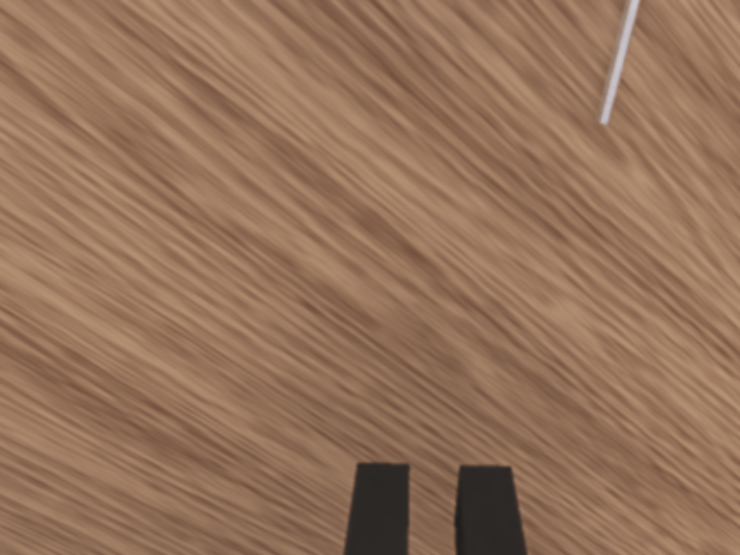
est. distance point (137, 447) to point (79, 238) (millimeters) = 81
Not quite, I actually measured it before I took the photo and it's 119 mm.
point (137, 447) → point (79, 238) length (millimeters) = 119
